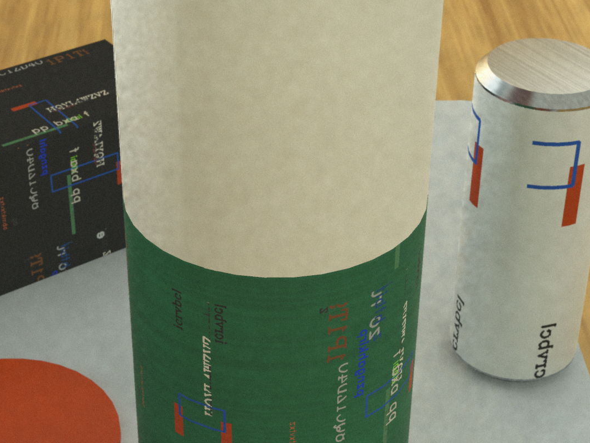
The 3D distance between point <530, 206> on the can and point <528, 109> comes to 1.6 inches.
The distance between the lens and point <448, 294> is 24.4 inches.
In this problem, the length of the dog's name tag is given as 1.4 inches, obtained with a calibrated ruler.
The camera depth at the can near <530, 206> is 20.4 inches.
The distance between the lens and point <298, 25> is 12.8 inches.
